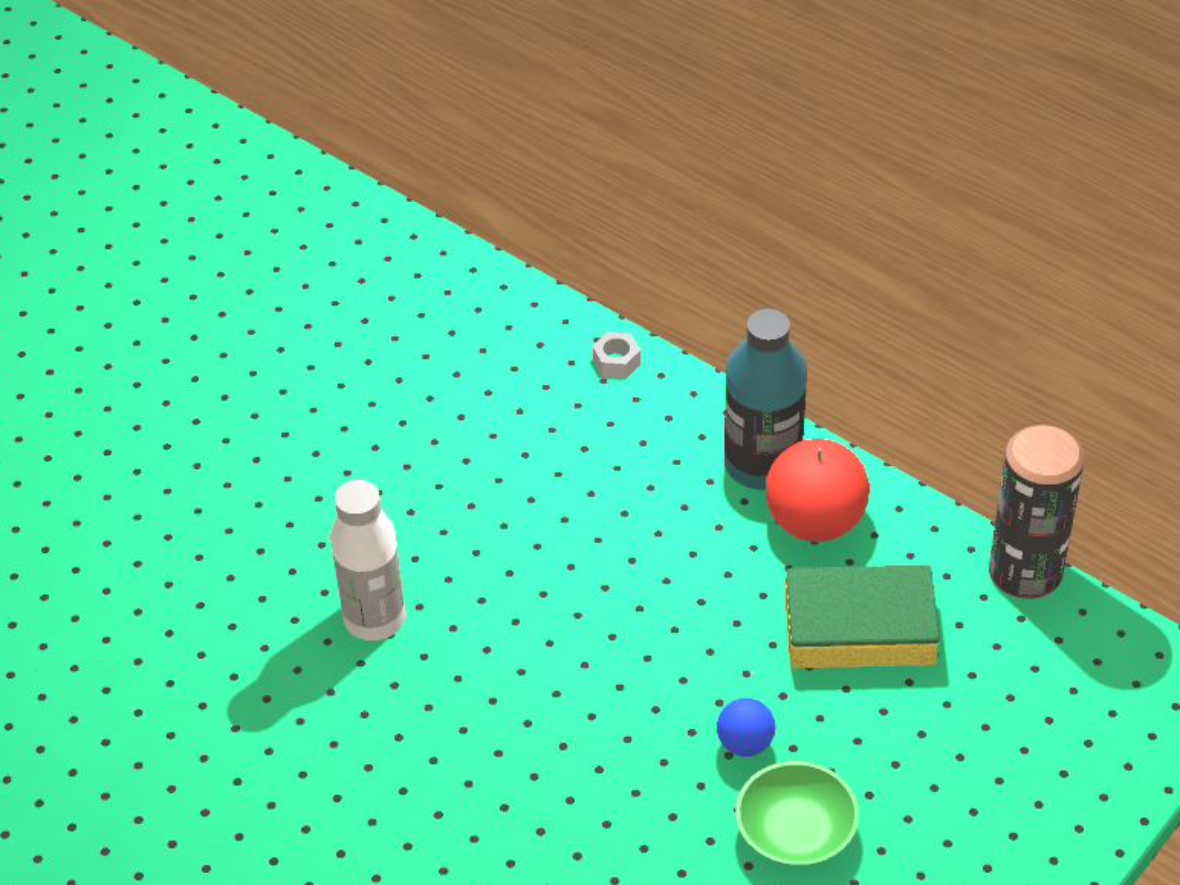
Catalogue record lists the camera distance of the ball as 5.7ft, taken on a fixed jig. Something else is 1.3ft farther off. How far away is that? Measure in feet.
7ft
